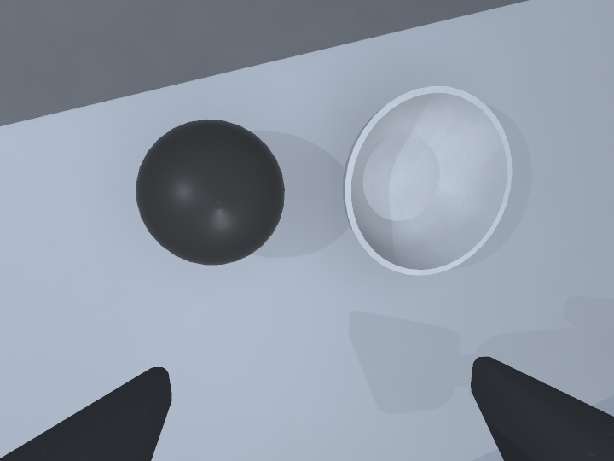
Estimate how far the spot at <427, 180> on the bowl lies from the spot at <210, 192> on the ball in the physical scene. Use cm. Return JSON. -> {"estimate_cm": 13.6}
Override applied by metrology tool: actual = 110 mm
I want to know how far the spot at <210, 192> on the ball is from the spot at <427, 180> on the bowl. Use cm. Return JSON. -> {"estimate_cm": 11}
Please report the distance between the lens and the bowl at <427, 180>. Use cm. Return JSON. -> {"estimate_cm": 18.7}
